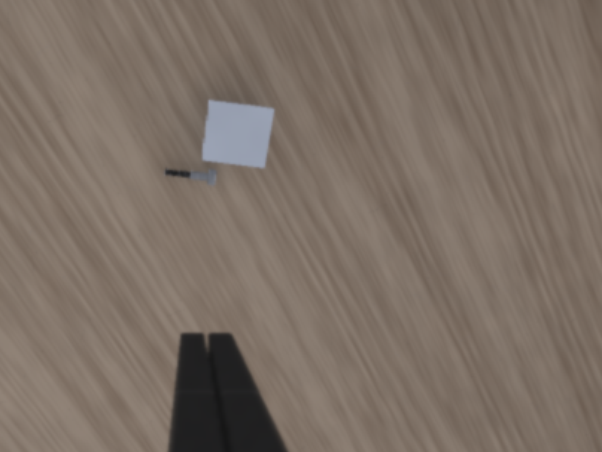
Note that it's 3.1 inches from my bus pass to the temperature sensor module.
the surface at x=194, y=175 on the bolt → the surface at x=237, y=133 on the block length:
1.9 inches.
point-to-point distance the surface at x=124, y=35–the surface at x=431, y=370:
13.8 inches.
